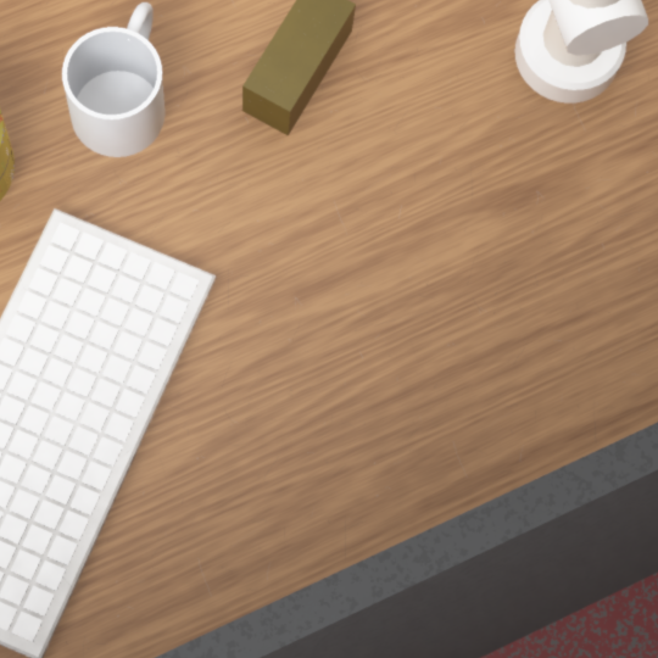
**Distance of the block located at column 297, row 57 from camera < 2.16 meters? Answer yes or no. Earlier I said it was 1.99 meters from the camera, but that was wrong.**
yes

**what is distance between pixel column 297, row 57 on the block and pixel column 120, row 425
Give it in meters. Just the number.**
0.3

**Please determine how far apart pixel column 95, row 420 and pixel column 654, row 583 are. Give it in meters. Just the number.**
0.83

